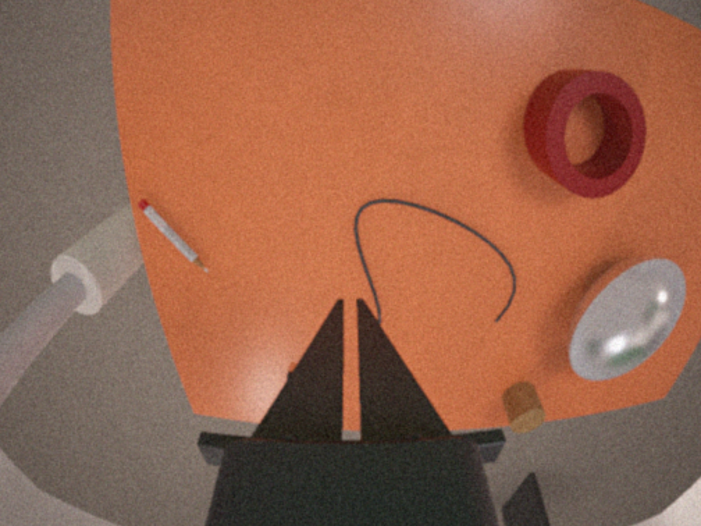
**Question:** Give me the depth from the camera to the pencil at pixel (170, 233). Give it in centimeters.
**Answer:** About 35 centimetres.

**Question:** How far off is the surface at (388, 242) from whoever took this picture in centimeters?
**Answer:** 36 centimetres from the camera.

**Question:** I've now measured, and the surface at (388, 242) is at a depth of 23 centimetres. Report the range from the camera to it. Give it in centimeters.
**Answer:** The depth is 23 centimetres.

